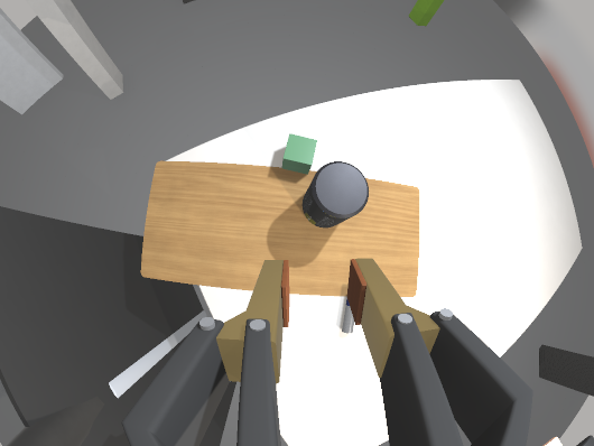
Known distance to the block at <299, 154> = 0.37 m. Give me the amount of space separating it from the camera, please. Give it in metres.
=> 0.37
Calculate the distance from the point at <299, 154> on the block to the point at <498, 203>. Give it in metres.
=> 0.48
